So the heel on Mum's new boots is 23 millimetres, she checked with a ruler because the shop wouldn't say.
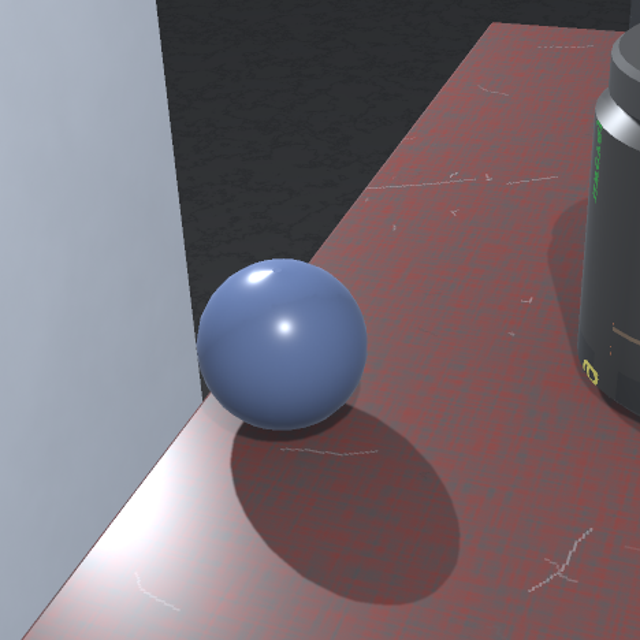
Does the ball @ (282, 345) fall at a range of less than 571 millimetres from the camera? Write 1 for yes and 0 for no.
1
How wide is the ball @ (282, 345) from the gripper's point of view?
53 millimetres
